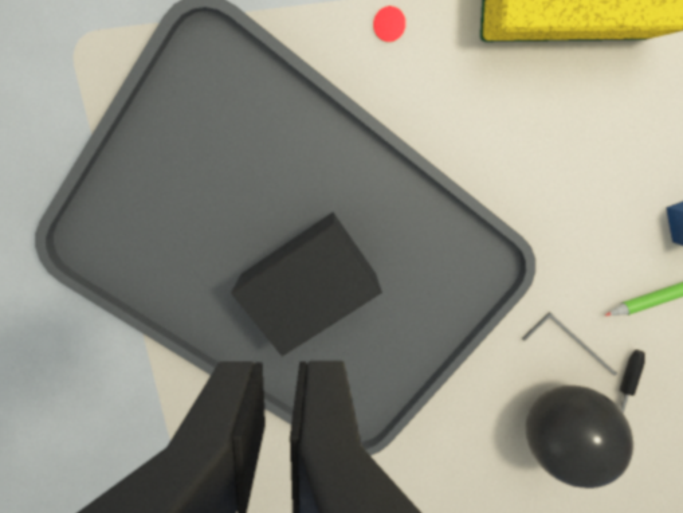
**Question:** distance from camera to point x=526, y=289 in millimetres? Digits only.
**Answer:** 317

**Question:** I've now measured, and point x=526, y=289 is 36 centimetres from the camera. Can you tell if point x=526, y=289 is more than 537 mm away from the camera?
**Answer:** no

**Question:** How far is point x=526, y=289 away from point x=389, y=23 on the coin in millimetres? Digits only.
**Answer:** 214

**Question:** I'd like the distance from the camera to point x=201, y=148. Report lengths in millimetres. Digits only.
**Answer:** 333

